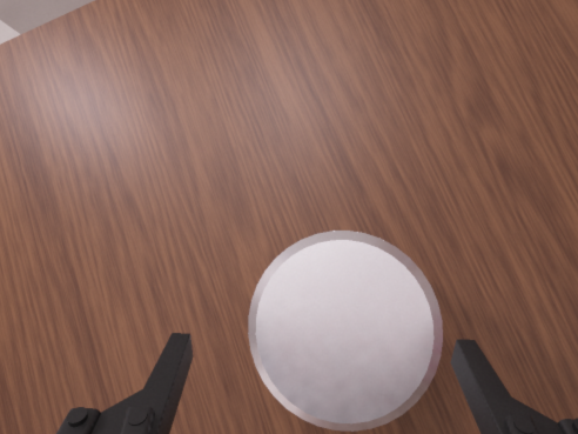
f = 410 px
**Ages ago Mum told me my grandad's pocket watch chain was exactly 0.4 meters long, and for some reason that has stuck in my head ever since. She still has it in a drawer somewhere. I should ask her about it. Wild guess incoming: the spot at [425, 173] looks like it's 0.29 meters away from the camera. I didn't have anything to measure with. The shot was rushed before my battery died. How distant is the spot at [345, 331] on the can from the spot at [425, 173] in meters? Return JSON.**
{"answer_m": 0.148}

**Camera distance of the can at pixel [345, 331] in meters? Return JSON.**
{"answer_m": 0.153}

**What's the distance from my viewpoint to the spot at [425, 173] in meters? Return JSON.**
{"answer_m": 0.263}

